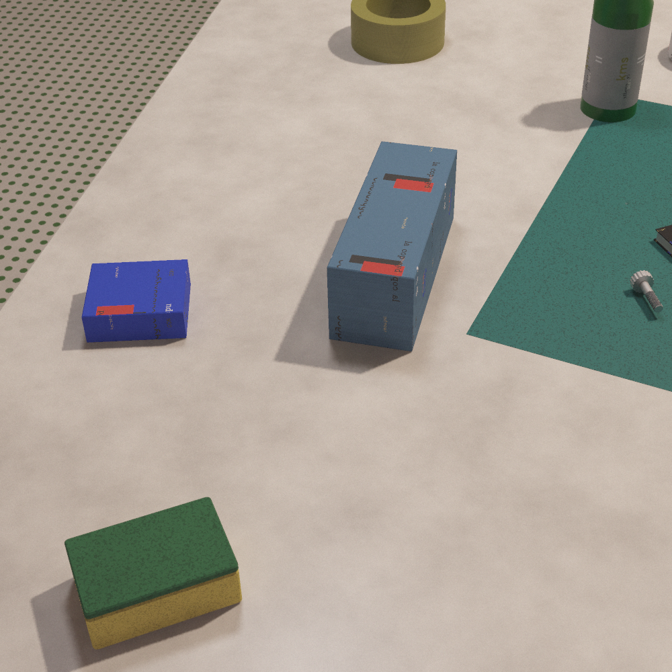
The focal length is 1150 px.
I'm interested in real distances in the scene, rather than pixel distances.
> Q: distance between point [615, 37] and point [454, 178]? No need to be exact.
The distance is about 0.26 meters.
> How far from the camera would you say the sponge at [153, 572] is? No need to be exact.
Roughly 0.73 meters from the viewpoint.
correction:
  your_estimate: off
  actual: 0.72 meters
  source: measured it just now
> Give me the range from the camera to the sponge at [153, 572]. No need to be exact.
0.72 meters, going by the figure you gave.
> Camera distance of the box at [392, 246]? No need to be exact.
0.92 meters from the camera.
